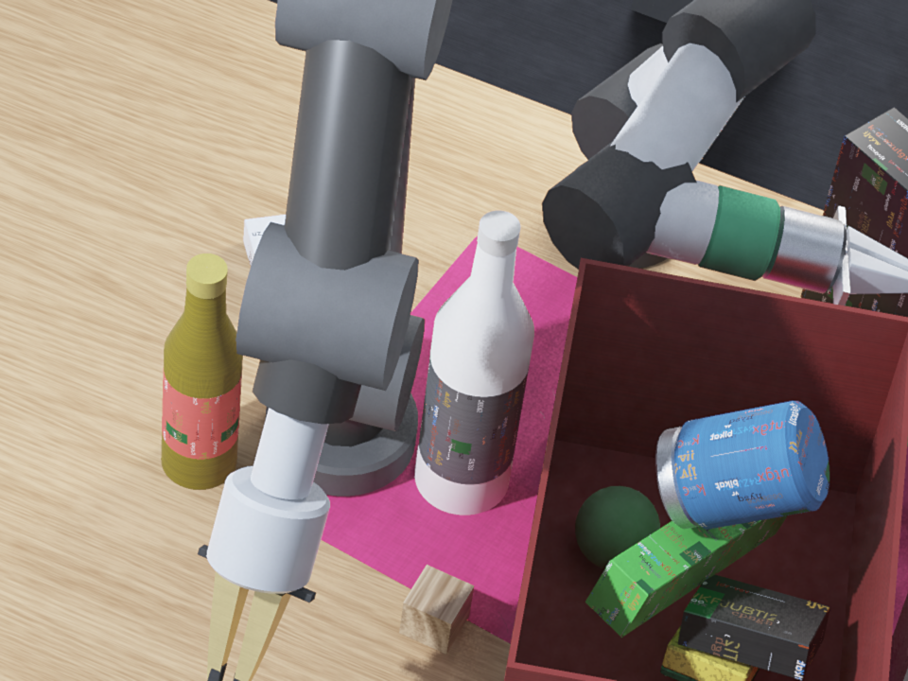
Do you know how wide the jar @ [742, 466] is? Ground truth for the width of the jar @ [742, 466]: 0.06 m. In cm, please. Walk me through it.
True size: about 6.0 cm (your figure)
No estimate is needed, so the answer is 6.0 cm.
